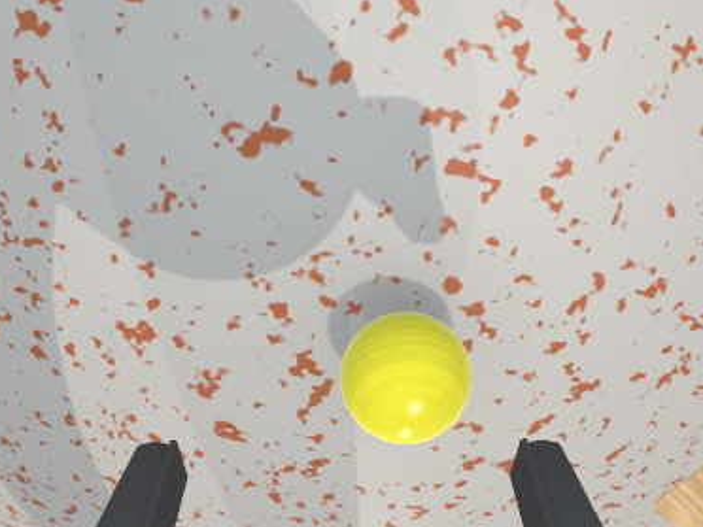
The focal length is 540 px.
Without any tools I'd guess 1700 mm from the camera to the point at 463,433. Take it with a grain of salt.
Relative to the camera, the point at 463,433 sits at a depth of 197 mm.
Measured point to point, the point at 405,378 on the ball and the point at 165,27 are 113 mm apart.
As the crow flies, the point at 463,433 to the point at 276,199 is 116 mm.
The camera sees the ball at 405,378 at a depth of 138 mm.
